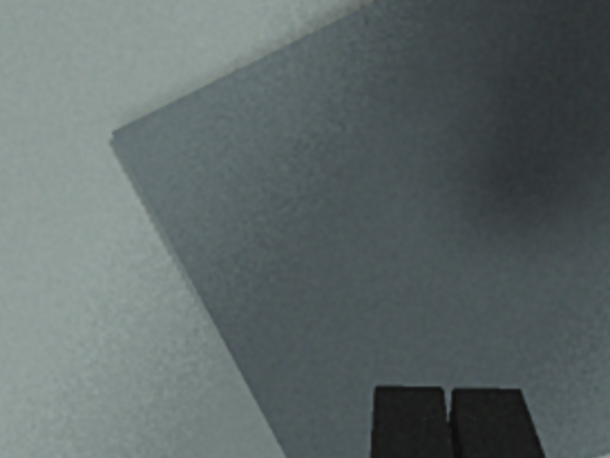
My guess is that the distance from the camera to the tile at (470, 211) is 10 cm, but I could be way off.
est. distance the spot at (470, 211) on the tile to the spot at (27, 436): 10.8 cm
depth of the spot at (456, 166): 14.4 cm
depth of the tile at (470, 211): 14.6 cm
